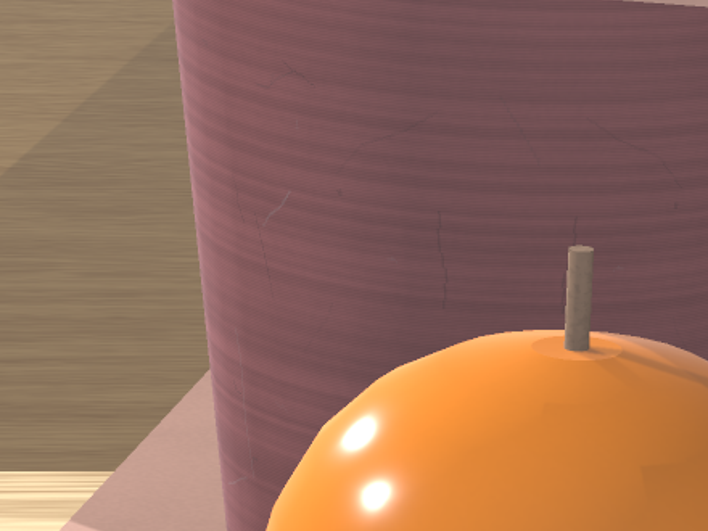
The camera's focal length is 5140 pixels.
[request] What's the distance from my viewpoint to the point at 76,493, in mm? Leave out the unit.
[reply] 1133
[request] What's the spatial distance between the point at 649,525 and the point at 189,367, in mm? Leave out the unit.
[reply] 3092
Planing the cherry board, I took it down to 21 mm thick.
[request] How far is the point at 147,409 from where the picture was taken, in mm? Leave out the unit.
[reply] 3473
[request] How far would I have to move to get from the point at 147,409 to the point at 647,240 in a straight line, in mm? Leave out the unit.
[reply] 2914
